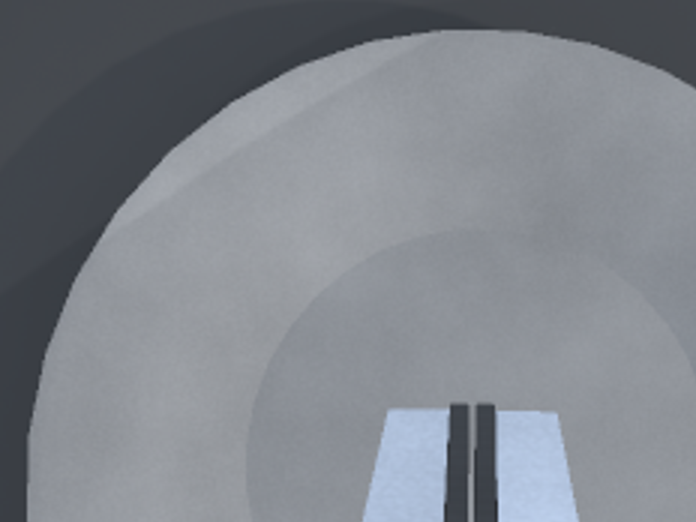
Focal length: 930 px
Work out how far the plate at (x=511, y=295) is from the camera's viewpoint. 205 millimeters
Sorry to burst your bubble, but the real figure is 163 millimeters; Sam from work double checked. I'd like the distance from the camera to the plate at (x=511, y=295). 163 millimeters
